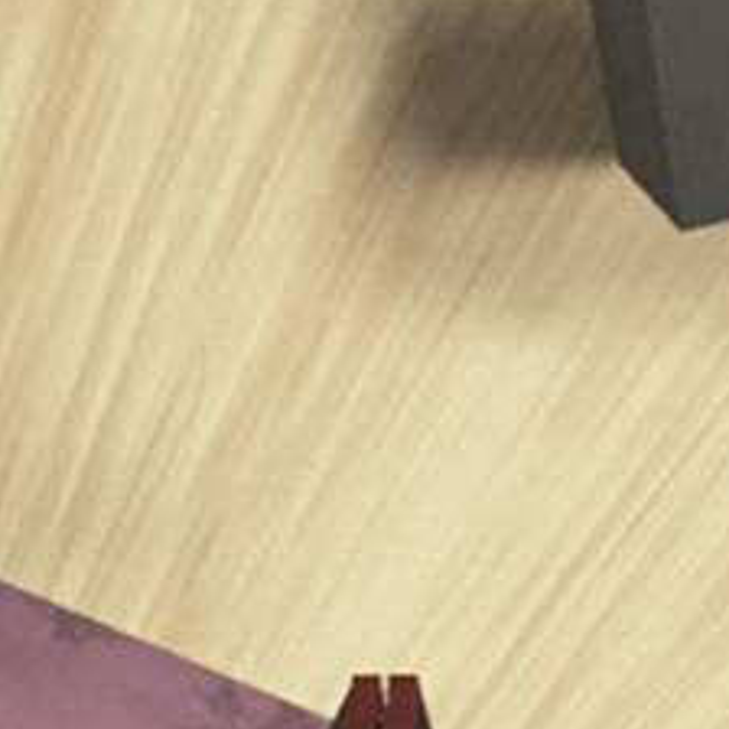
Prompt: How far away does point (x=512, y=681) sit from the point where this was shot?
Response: About 0.249 m.

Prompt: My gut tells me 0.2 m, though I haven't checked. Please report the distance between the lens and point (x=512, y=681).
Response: About 0.249 m.

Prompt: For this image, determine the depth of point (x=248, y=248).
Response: About 0.202 m.

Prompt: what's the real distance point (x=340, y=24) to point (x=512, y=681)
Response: About 0.193 m.

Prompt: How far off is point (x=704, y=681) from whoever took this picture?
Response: About 0.241 m.

